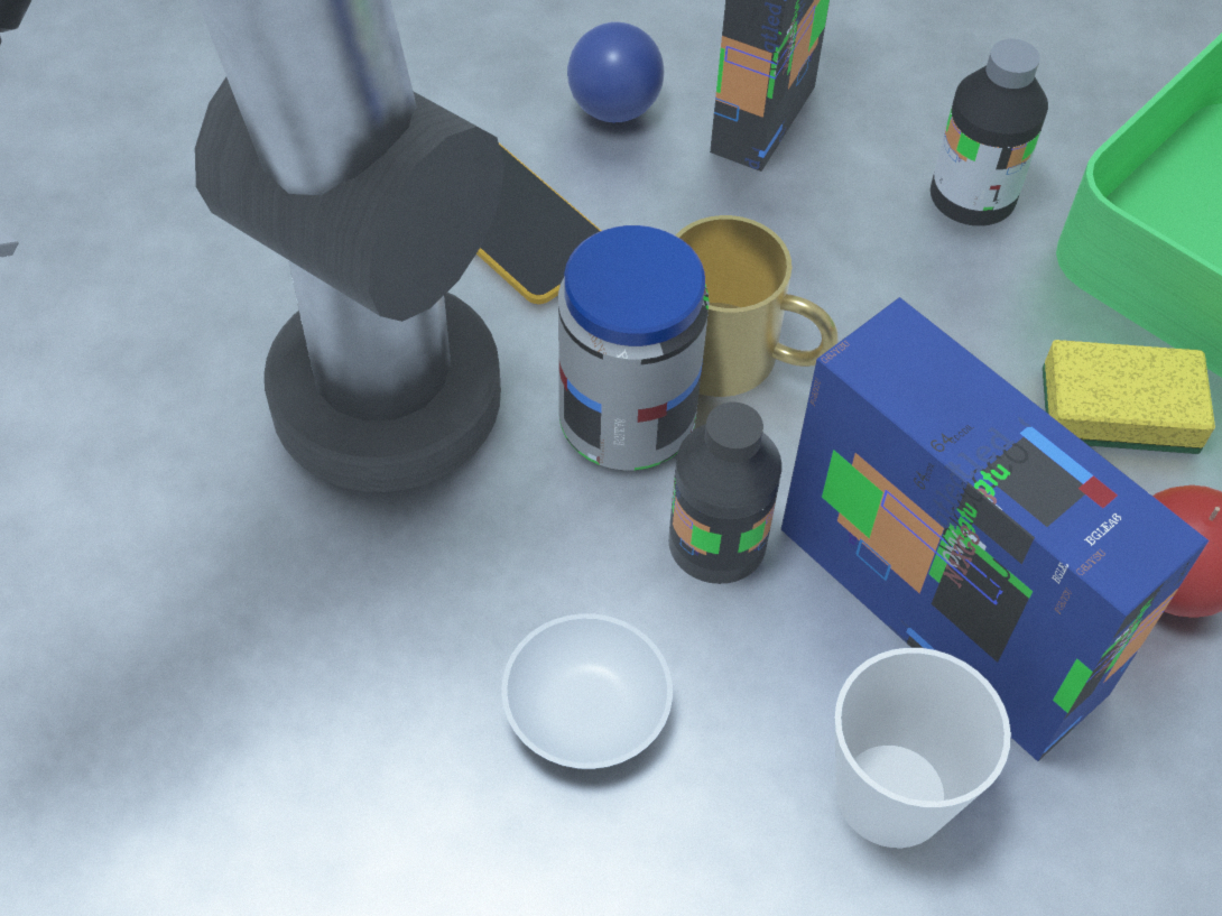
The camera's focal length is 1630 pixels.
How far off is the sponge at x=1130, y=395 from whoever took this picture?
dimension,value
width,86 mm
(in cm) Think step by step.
Physical span = 8.6 cm (your figure)
Edge pixels: (1125, 447), (1132, 346)
Span in the image = sqrt((1132 - 1125)**2 + (447 - 346)**2) = 101 px
Depth = focal length * physical span / span in the image = 1630 * 8.6 / 101 = 138.8 cm
